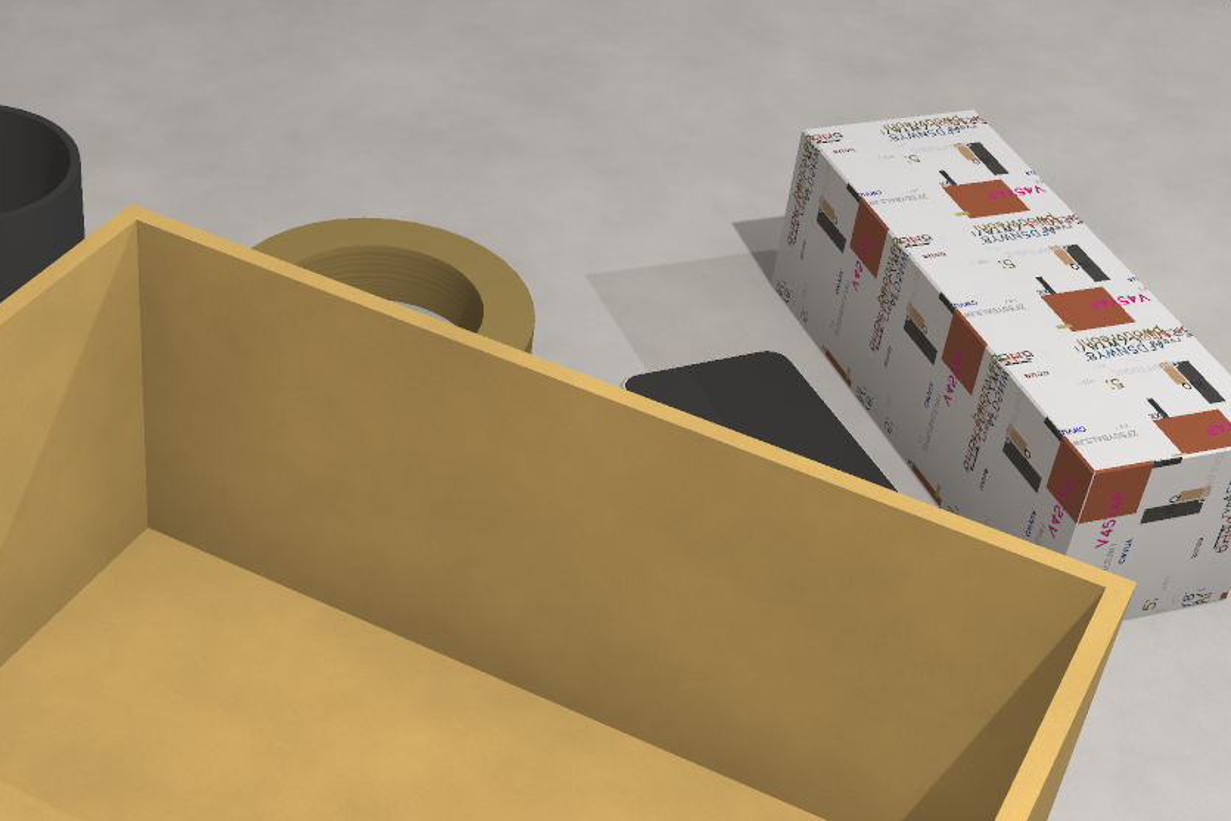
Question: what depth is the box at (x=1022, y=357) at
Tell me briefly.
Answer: The box at (x=1022, y=357) has a depth from the camera of 0.69 meters.

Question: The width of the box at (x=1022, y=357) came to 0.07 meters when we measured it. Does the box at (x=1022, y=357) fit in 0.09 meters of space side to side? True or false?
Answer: true

